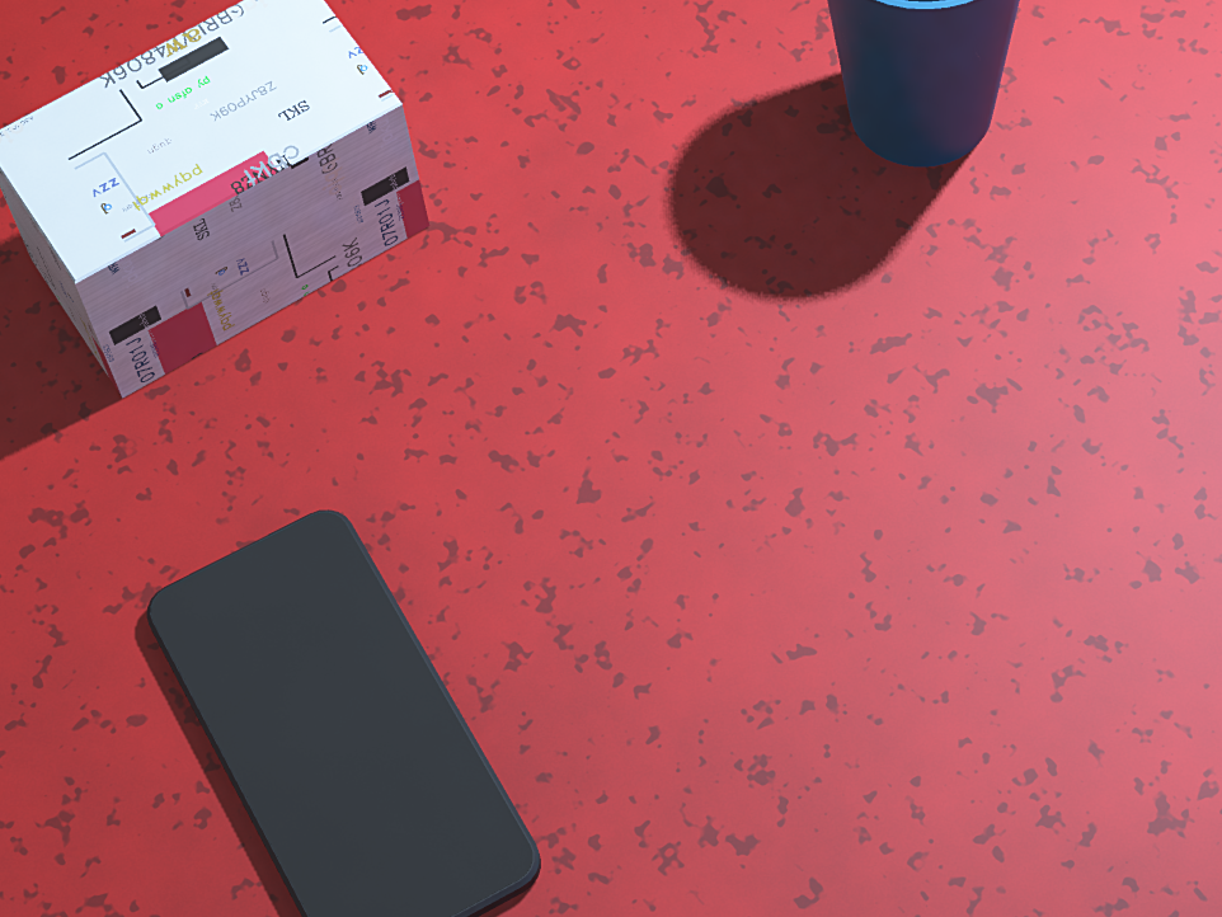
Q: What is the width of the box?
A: 138 millimetres
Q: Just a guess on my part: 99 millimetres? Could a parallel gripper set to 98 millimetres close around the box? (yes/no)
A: no
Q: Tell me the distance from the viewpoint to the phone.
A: 1028 millimetres
